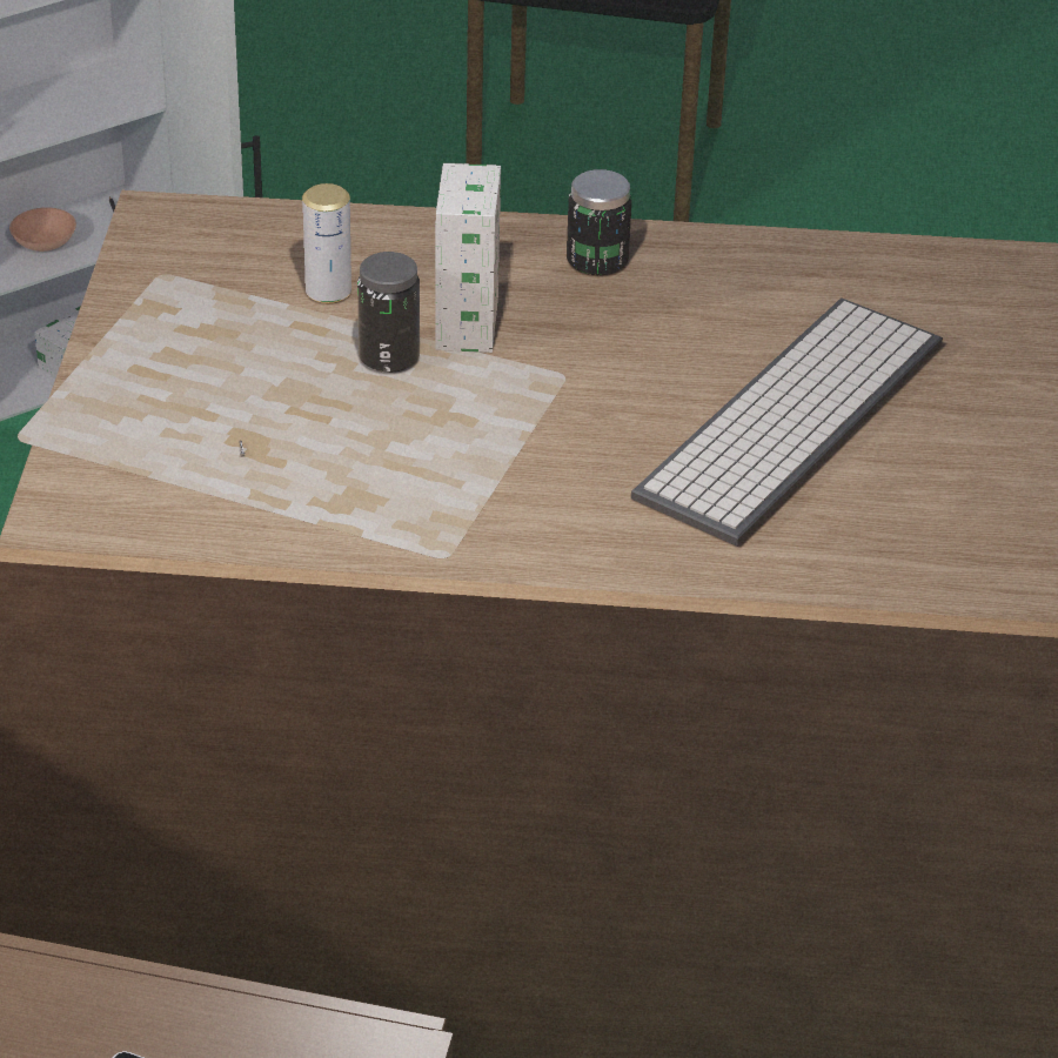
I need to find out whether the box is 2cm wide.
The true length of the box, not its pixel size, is 21cm.
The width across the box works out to 7cm.
